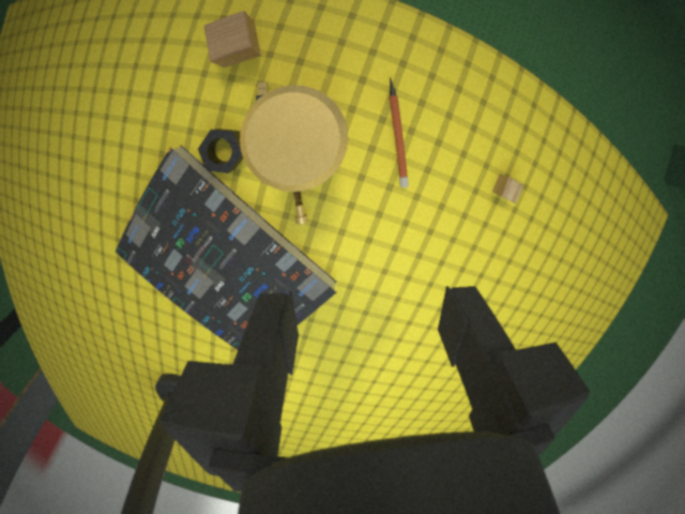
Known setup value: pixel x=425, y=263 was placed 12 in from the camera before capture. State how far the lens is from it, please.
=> 12 in.
